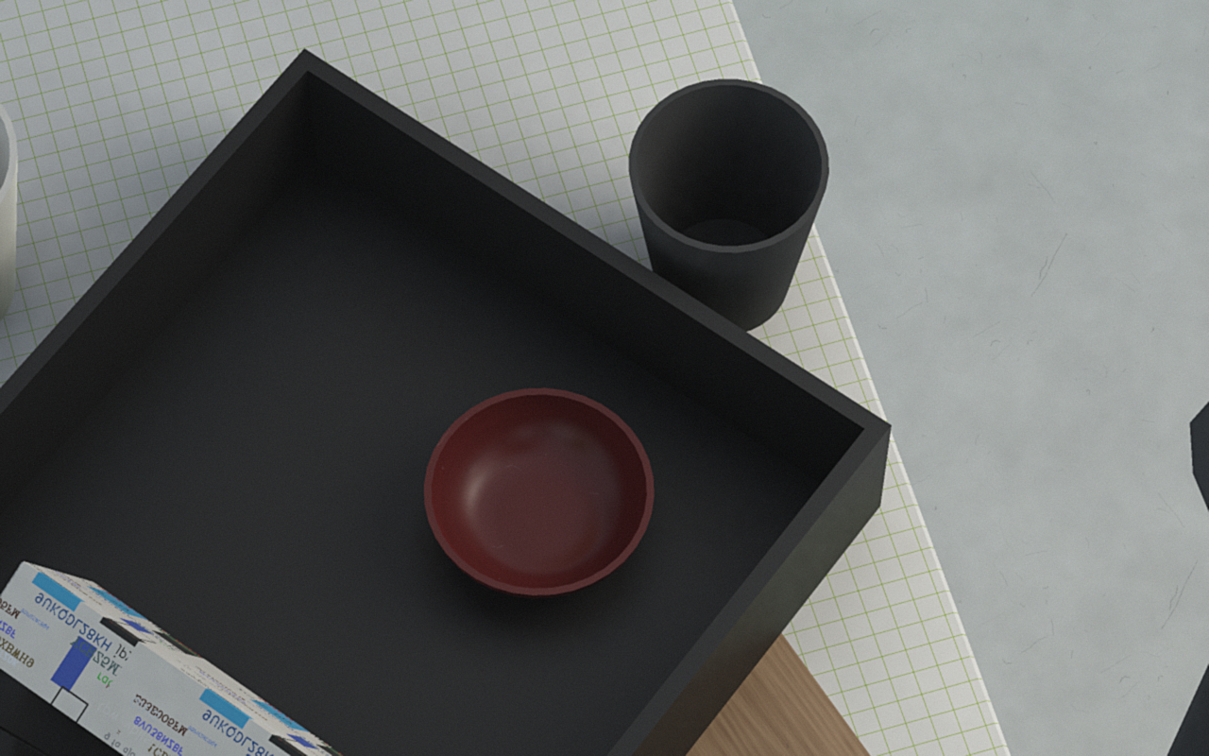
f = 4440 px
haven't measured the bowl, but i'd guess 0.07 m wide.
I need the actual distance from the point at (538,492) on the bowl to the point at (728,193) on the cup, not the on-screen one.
0.16 m.

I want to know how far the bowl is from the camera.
1.85 m.

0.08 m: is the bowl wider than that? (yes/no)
Yes.

